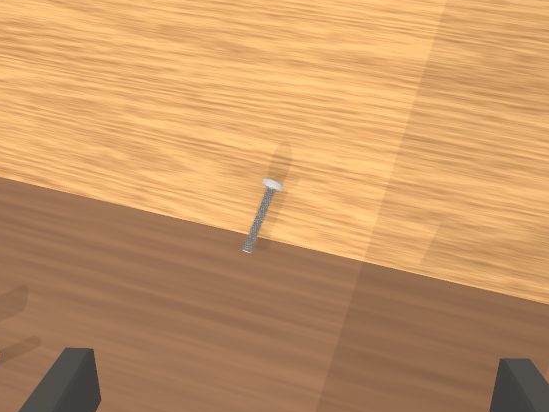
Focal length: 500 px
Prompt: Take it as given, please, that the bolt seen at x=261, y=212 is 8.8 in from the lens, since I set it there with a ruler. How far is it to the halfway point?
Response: It works out to 4.4 in.

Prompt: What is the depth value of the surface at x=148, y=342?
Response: The camera is 9.2 in from the surface at x=148, y=342.

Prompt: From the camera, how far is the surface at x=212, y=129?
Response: 9.3 in from the camera.

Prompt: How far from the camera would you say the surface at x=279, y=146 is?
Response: 9.1 in.

